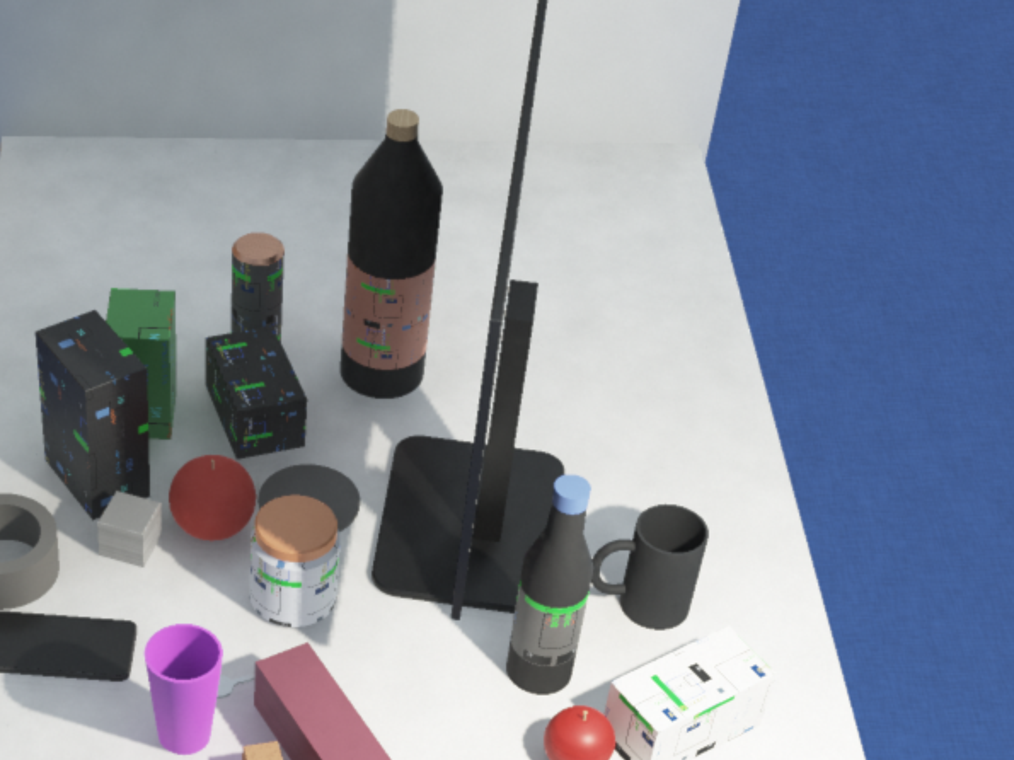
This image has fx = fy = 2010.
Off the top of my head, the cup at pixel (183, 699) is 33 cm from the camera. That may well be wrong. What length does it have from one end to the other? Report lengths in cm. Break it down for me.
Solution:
Depth ≈ 173.1 cm
Opposite edges: (184, 624), (184, 754)
Size in the image = 754 - 624 = 130 px
Actual size = depth * size in the image / focal length = 173.1 * 130 / 2010 = 11.2 cm
